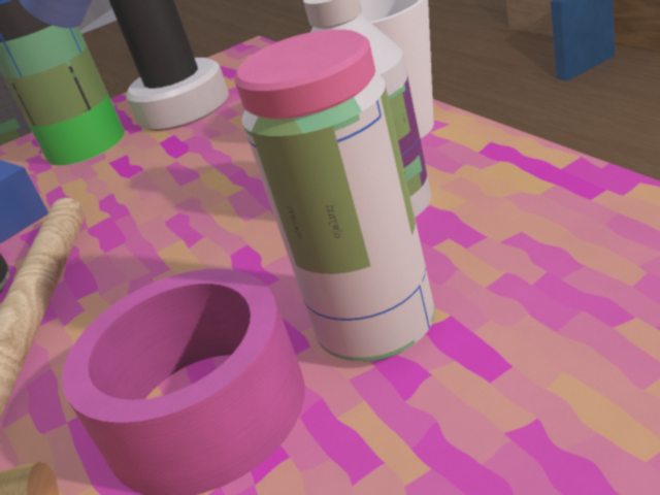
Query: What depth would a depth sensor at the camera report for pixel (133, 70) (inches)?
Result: 146.7
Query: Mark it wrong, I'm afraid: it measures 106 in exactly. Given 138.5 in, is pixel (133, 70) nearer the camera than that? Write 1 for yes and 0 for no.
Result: 1
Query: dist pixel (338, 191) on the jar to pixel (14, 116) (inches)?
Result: 79.9
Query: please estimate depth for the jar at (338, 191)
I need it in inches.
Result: 8.4
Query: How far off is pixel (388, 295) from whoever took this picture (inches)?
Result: 9.3
